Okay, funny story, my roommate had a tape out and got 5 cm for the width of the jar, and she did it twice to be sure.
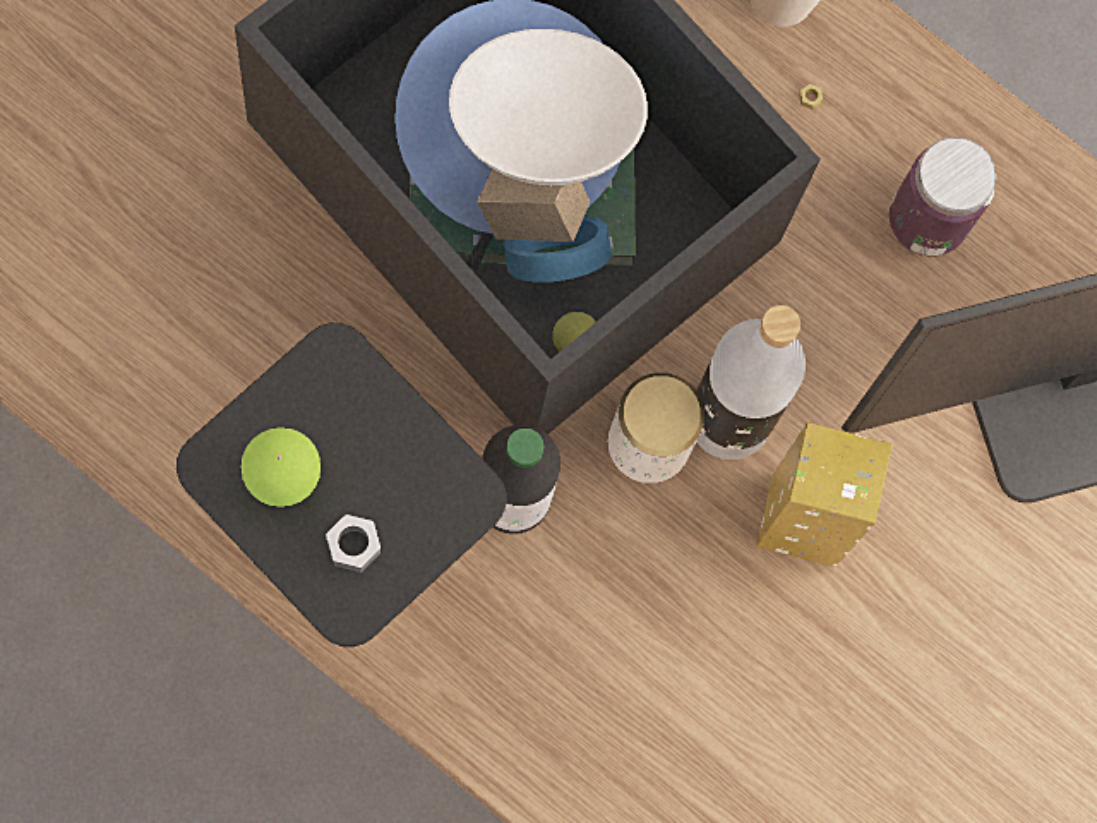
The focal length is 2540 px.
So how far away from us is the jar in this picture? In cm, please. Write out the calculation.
Physical span: about 5.0 cm (your figure)
Edge pixels: (908, 173), (978, 220)
Span in pixels = sqrt((978 - 908)^2 + (220 - 173)^2) = 84 px
Distance from the camera = focal length * physical span / span in pixels = 2540 * 5.0 / 84 = 151.2 cm
